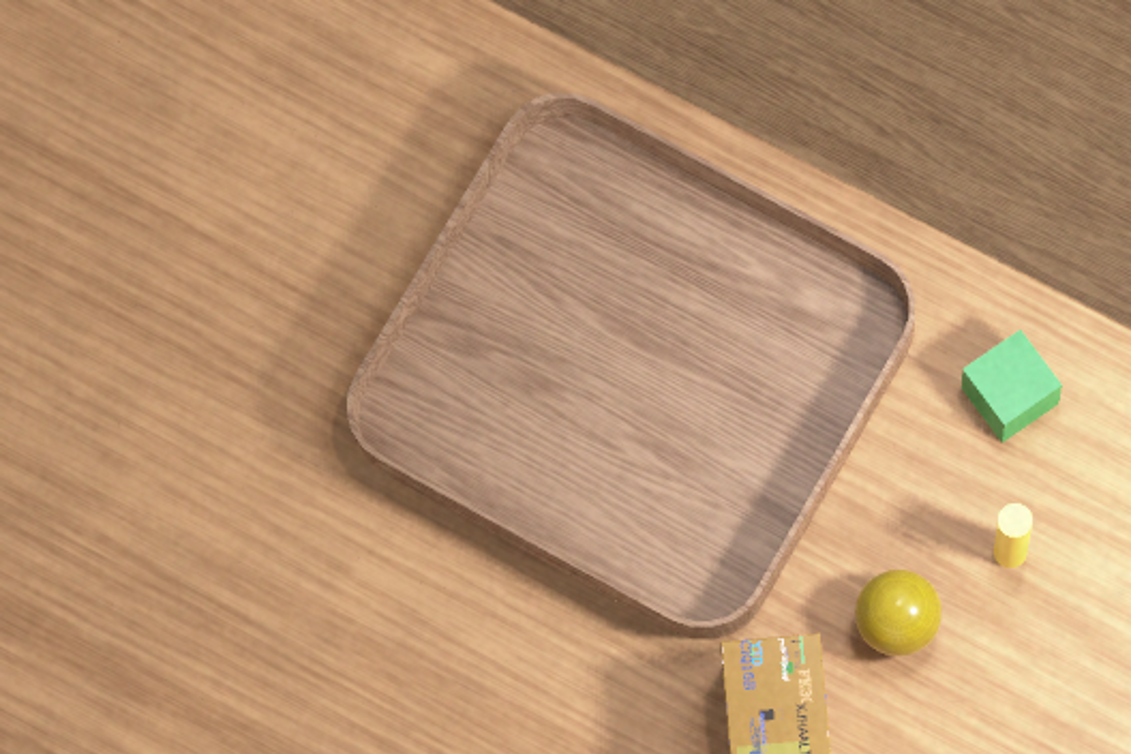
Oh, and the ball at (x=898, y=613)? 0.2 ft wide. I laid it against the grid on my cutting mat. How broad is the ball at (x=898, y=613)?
0.2 ft

